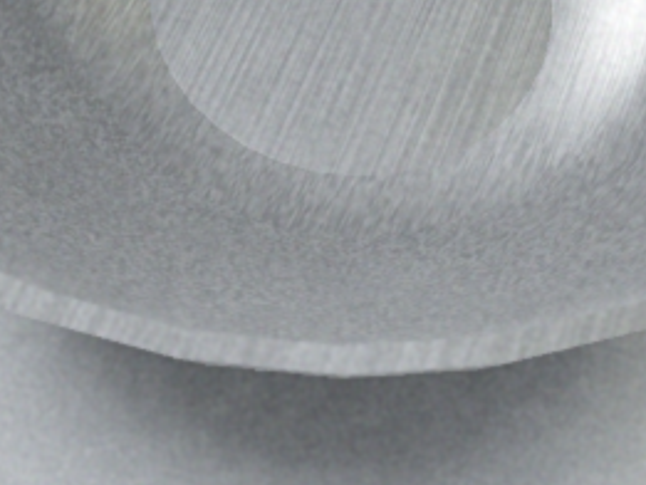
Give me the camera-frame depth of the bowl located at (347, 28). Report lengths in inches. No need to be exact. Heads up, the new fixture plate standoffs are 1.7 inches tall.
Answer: About 8 inches.
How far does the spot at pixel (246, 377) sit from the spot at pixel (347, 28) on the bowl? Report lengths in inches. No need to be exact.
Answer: About 3 inches.
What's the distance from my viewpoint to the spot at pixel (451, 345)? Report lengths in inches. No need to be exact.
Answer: About 4 inches.
